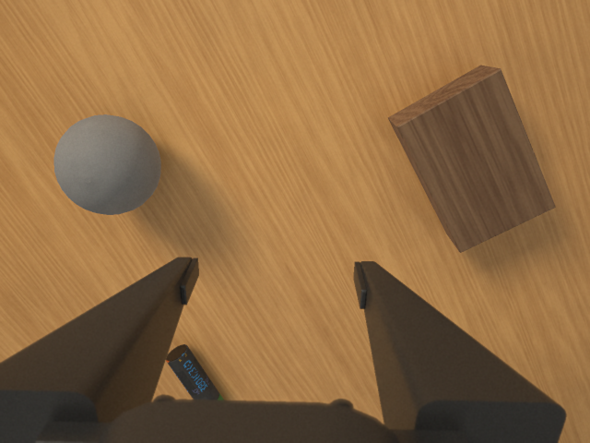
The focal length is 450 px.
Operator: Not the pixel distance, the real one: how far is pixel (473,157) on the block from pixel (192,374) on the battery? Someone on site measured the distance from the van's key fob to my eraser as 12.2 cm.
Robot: The distance is about 24.2 cm.
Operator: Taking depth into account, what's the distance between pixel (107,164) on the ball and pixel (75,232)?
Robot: I'd say 9.8 cm.
